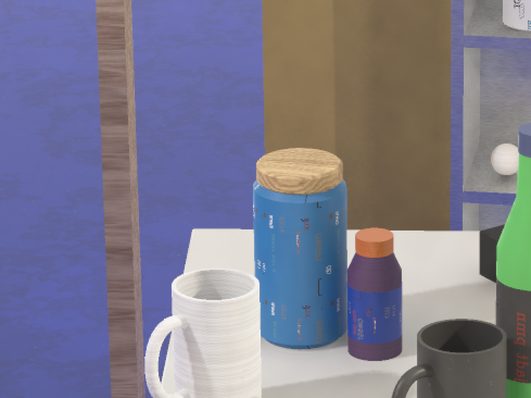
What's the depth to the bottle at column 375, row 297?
2.76 meters.
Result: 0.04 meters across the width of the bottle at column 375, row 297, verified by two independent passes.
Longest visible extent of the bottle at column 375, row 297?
0.1 meters.
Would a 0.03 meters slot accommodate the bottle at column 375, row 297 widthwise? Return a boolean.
False
